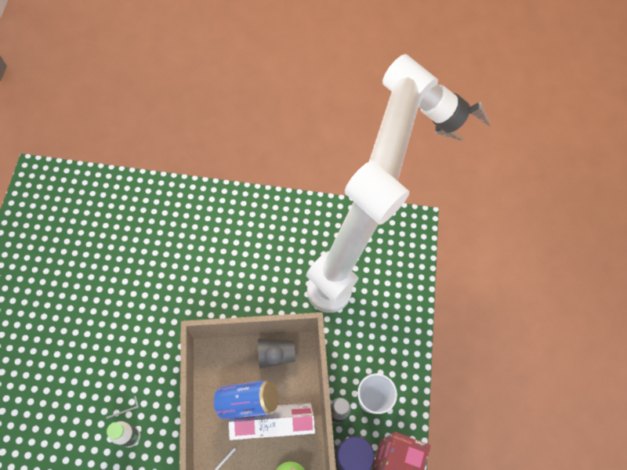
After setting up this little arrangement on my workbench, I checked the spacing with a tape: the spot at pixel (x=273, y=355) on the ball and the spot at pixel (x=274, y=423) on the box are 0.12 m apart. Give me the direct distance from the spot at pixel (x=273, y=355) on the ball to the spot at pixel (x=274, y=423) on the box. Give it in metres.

0.12 m

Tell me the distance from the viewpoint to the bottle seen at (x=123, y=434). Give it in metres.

approx. 1.05 m

